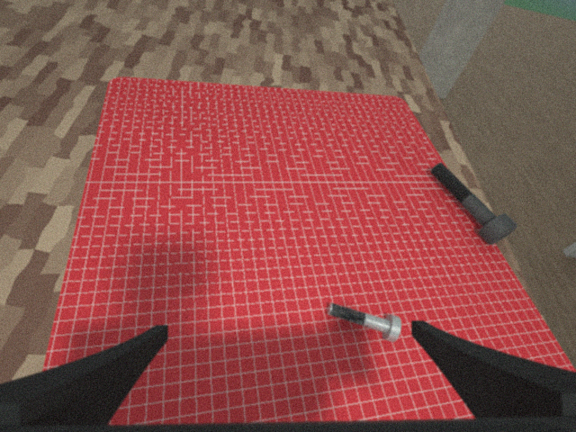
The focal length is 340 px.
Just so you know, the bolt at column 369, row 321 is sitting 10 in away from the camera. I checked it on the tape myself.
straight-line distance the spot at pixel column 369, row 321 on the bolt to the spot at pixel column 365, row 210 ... 5 in.
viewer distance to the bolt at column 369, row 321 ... 10 in.
